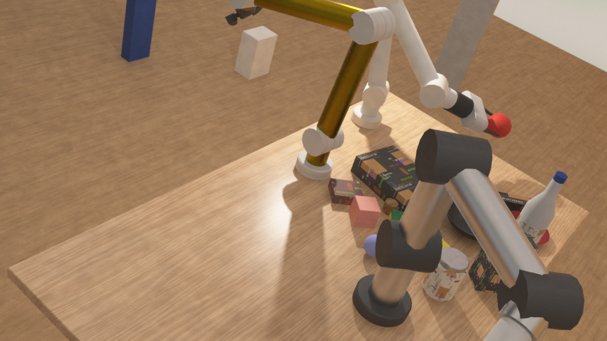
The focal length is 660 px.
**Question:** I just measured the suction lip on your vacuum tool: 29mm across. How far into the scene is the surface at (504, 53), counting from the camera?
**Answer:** The surface at (504, 53) sits about 5435mm away.

